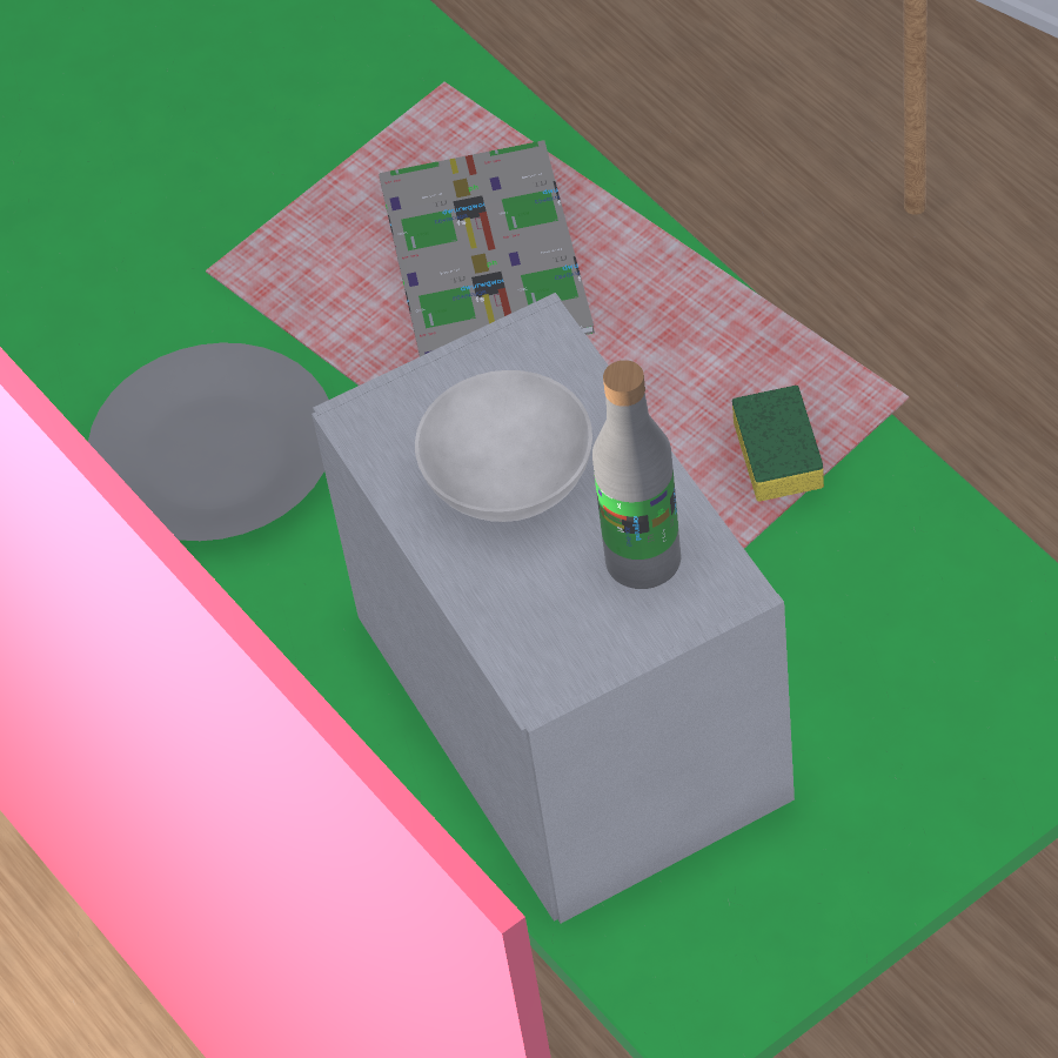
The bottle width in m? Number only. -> 0.06
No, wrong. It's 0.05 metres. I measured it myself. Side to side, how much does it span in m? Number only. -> 0.05
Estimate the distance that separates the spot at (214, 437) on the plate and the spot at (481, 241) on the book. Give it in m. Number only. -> 0.27
